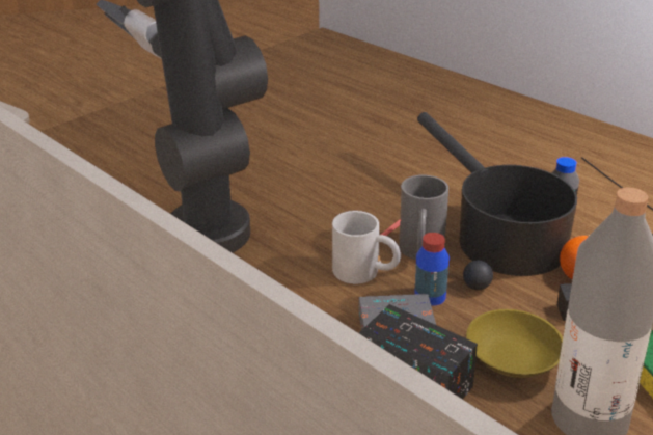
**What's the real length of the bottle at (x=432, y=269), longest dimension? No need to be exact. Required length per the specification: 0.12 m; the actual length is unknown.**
0.1 m

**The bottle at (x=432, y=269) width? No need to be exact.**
0.04 m

